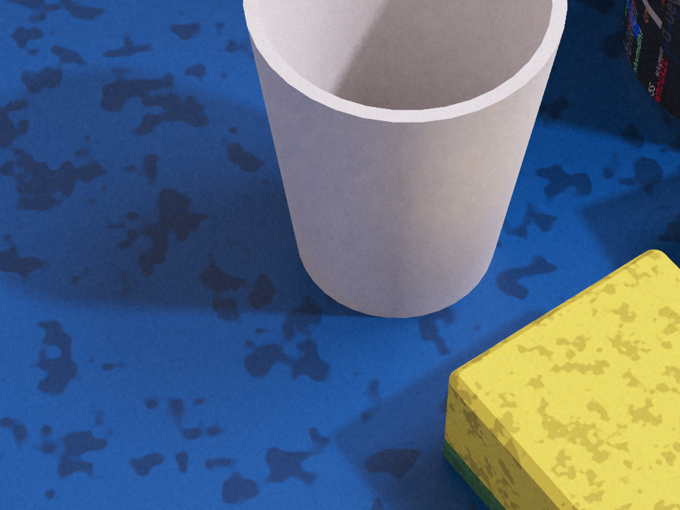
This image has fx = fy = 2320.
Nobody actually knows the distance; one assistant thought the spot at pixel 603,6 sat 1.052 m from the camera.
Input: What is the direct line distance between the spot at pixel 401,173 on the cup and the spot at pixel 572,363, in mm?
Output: 54
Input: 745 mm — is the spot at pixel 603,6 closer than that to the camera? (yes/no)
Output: yes
